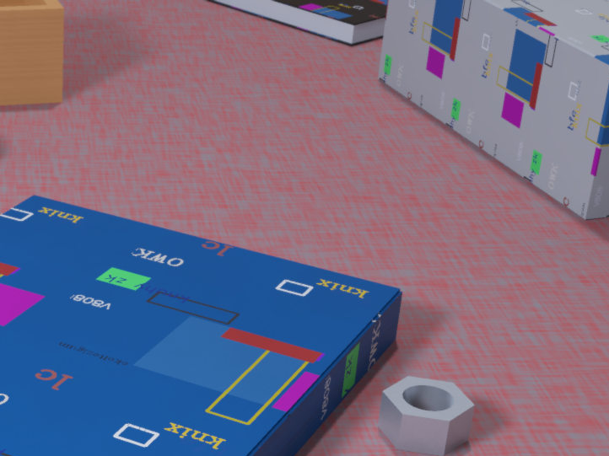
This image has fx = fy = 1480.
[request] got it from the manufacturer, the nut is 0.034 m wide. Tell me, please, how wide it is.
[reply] 0.034 m
